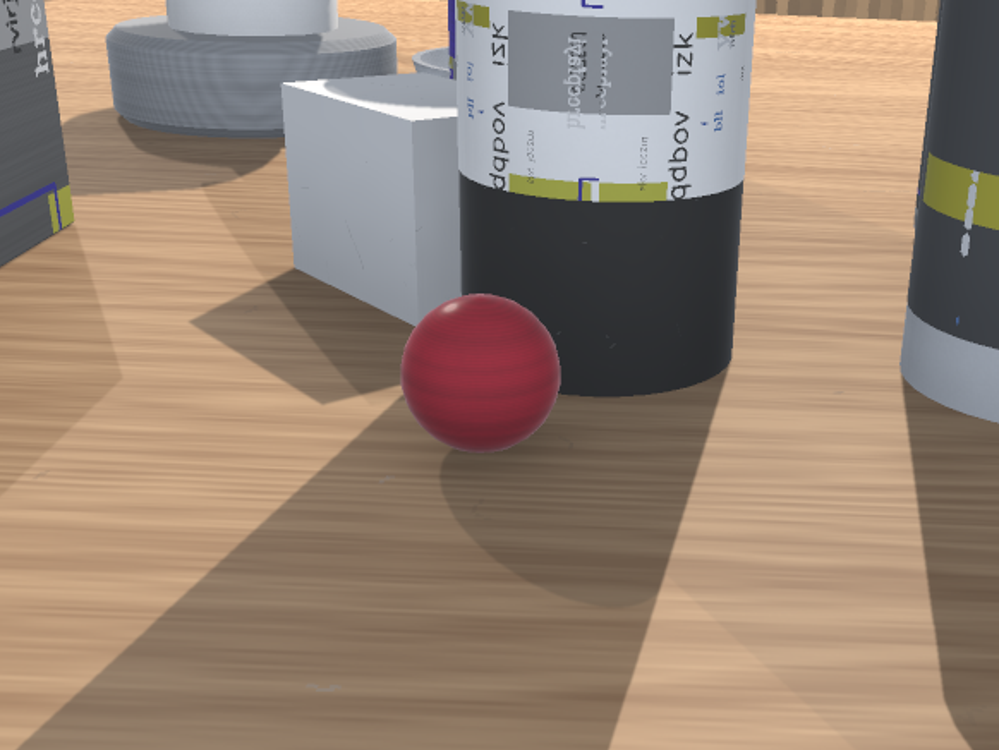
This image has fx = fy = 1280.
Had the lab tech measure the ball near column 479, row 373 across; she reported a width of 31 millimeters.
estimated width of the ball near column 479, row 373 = 31 millimeters
